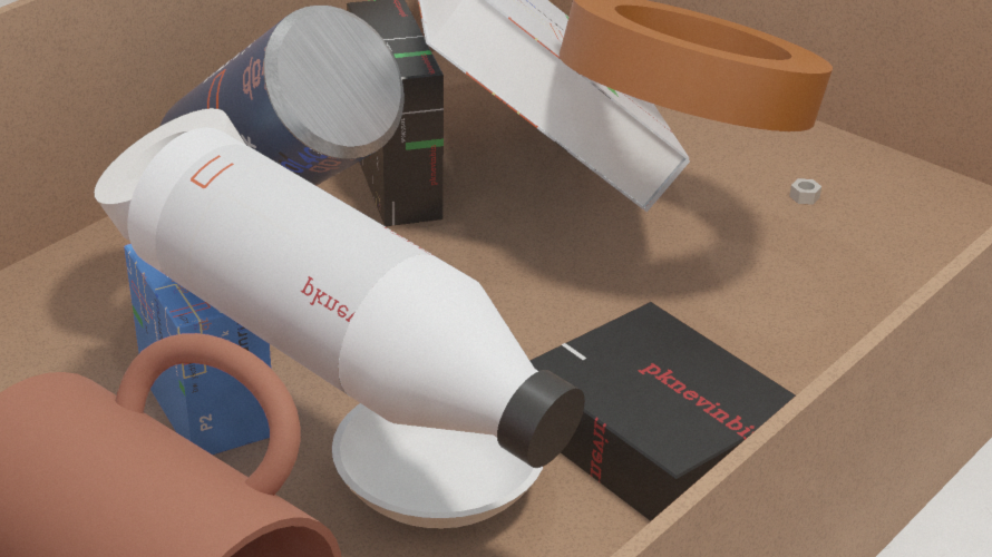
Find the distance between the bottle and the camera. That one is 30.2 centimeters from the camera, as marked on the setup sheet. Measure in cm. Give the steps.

Distance from the camera = 30.2 cm, as given
No estimate is needed, so the answer is 30.2 cm.
